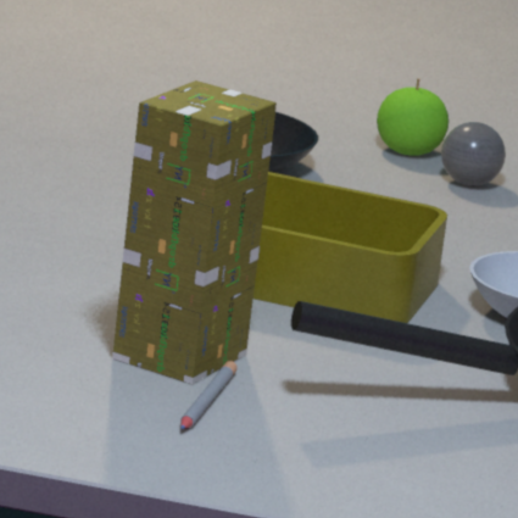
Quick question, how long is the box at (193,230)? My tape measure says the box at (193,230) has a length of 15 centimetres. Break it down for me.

Real size ~ 15.0 cm (your figure)
Answer: 15.0 cm
